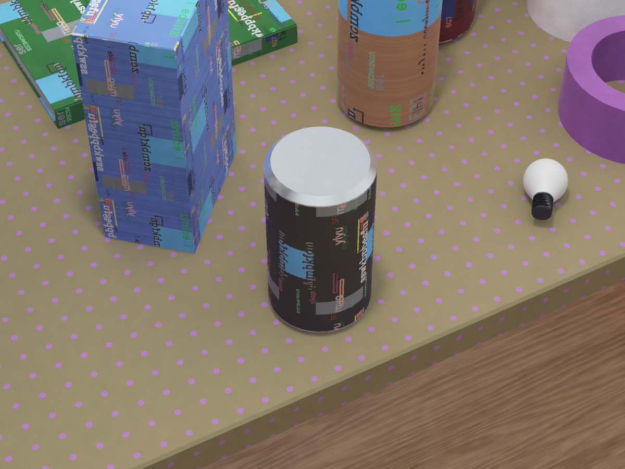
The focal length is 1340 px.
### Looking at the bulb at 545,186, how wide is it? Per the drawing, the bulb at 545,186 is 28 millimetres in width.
28 millimetres

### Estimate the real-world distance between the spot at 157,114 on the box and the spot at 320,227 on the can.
125 millimetres

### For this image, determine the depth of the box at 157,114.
811 millimetres

